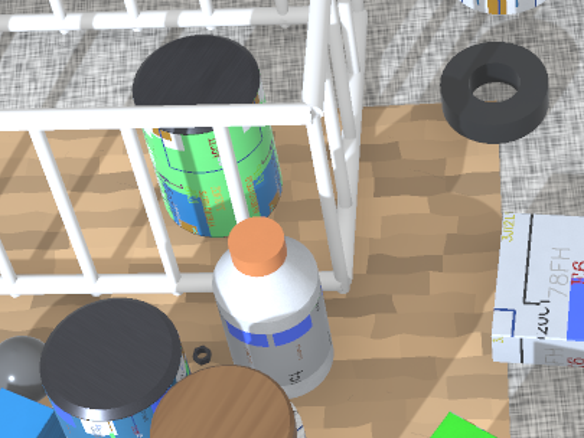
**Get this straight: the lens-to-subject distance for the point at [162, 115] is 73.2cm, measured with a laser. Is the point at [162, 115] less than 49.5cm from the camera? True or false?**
False

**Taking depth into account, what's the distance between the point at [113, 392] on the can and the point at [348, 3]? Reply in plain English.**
Measured point to point, the point at [113, 392] on the can and the point at [348, 3] are 23.4cm apart.

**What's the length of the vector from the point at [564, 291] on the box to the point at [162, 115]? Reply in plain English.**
Going straight from the point at [564, 291] on the box to the point at [162, 115] covers 19.1cm.

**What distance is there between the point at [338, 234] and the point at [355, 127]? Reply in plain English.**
Going straight from the point at [338, 234] to the point at [355, 127] covers 8.8cm.

